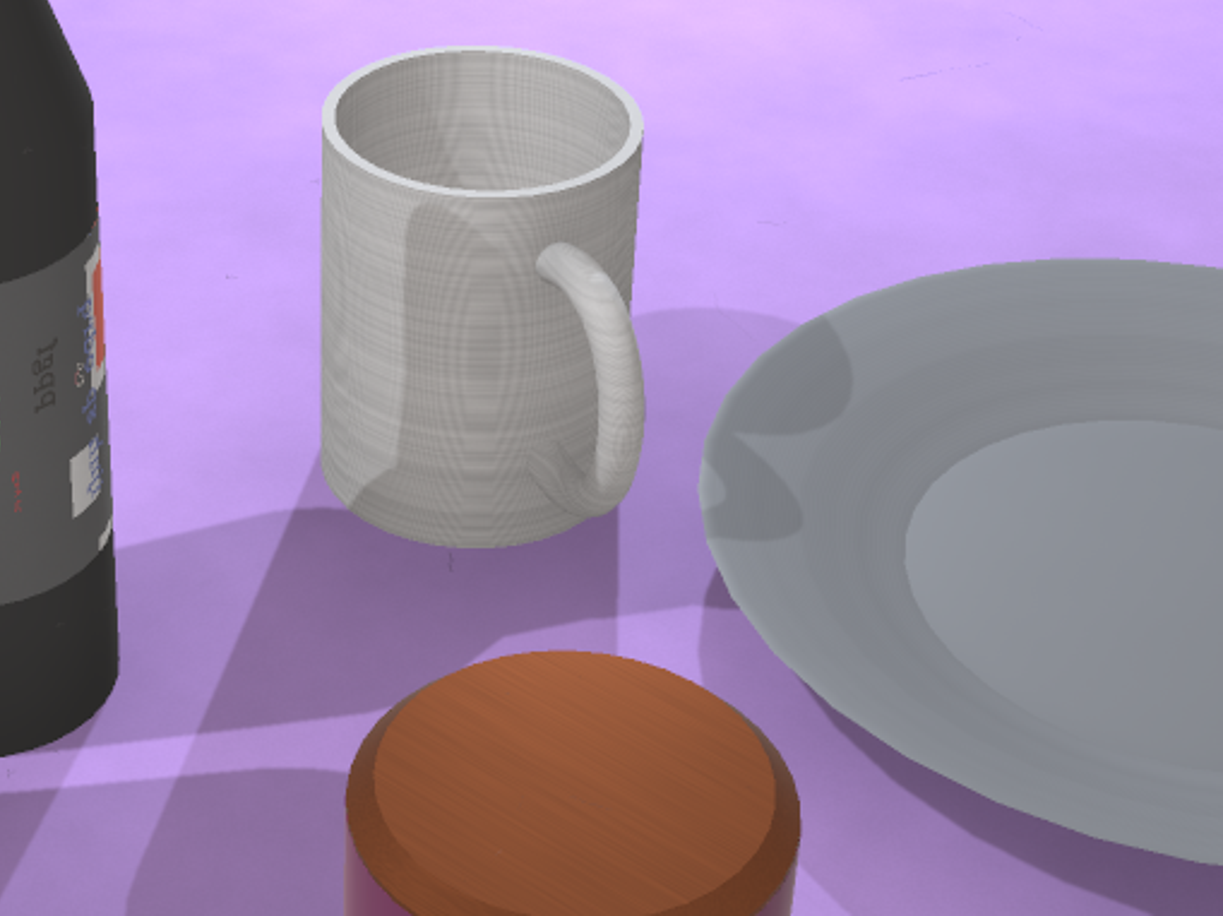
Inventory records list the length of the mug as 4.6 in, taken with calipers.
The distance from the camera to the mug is 23.8 in.
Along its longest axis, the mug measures 4.6 in.
